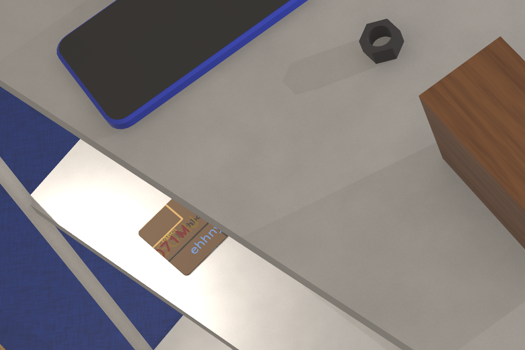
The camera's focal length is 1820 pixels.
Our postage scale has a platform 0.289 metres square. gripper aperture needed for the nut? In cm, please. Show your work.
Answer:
Distance from the camera ≈ 94.1 cm
Edge pixels: (361, 46), (402, 36)
Size in pixels = √((402 - 361)² + (46 - 36)²) = 42 px
Actual size = distance from the camera × size in pixels / focal length = 94.1 × 42 / 1820 = 2.2 cm
